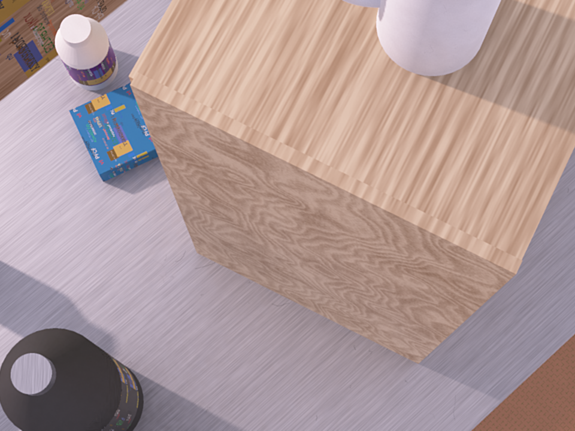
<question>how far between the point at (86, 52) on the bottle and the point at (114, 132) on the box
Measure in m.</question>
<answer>0.09 m</answer>
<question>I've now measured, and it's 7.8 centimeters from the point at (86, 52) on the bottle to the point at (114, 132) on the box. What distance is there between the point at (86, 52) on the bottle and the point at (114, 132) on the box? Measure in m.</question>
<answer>0.078 m</answer>
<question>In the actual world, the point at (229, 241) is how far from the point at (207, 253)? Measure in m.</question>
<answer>0.114 m</answer>
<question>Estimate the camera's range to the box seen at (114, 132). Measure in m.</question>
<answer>1.023 m</answer>
